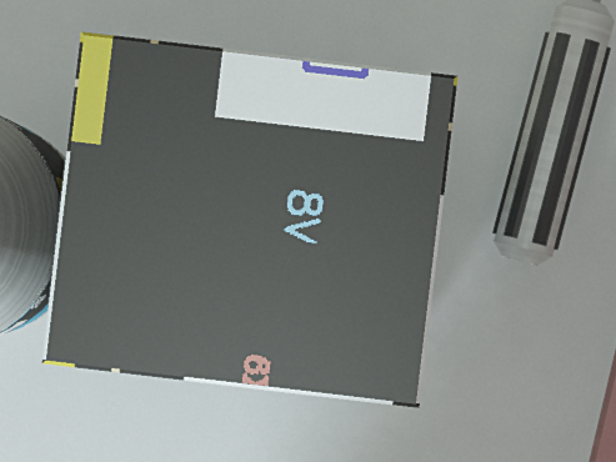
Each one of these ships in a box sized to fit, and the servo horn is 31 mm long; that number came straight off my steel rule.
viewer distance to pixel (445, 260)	596 mm
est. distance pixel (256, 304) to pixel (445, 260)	130 mm
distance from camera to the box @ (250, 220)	474 mm
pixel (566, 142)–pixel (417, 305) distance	119 mm
